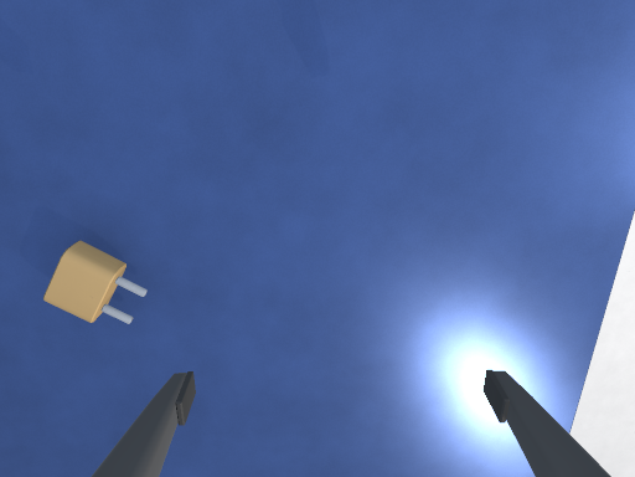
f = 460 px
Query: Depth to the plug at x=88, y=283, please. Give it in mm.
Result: Roughly 229 millimetres.
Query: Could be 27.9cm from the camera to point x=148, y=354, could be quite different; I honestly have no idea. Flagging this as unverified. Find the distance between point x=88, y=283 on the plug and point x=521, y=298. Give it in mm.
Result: Roughly 232 millimetres in a straight line.
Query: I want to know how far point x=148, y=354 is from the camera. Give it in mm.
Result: That's 267 millimetres.
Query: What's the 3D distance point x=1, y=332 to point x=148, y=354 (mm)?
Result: About 84 millimetres, straight-line.
